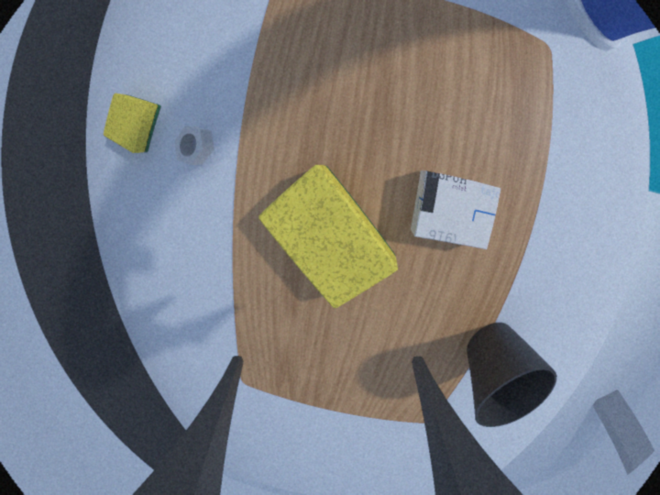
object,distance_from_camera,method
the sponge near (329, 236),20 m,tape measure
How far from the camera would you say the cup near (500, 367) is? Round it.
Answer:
16 centimetres
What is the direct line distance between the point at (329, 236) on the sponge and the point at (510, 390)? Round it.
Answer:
27 centimetres
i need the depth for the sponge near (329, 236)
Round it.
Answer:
Roughly 20 centimetres. The 20 m figure must have the wrong number or unit.
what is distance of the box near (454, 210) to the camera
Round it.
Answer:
18 centimetres
